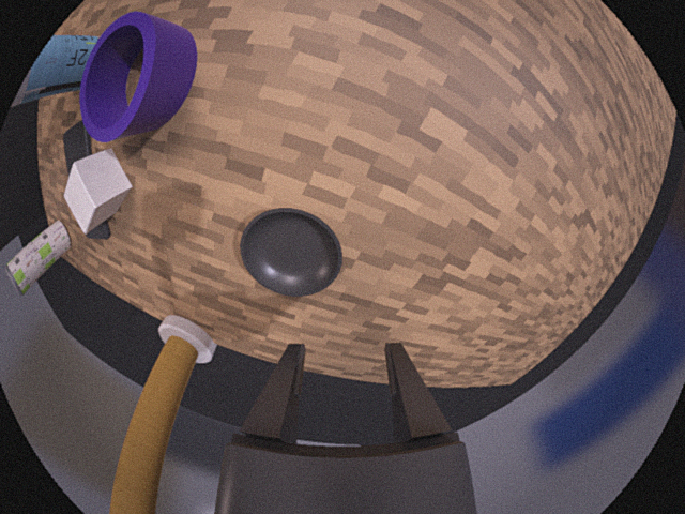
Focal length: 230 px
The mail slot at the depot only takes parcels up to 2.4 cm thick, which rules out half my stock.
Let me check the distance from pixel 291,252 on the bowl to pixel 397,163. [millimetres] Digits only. 108
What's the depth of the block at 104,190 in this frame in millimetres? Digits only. 112
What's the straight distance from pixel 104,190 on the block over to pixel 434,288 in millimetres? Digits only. 326
